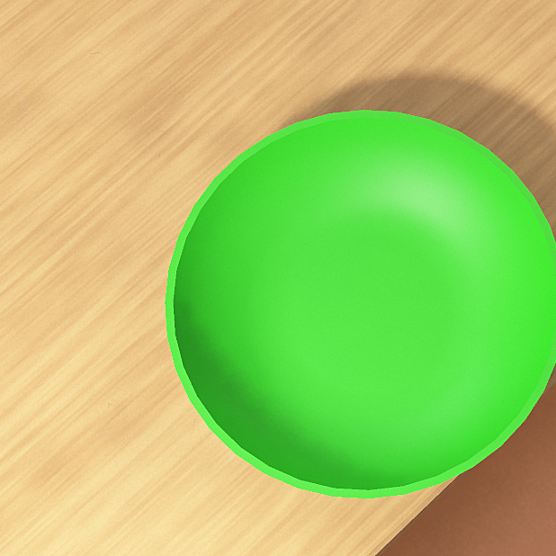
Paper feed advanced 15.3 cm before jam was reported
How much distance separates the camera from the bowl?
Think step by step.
Real size ≈ 14.5 cm
Endpoints: (225, 444), (505, 164)
Apparent size = √((505 - 225)² + (444 - 164)²) = 396 px
Focal length ≈ 1140 px
Depth = focal length × real size / apparent size = 1140 × 14.5 / 396 = 41.7 cm
